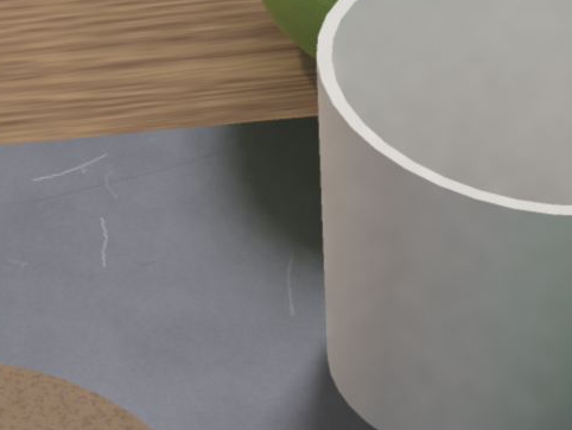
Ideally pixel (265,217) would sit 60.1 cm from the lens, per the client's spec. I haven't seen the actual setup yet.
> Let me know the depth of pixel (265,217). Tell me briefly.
Pixel (265,217) sits 95.7 cm from the camera.
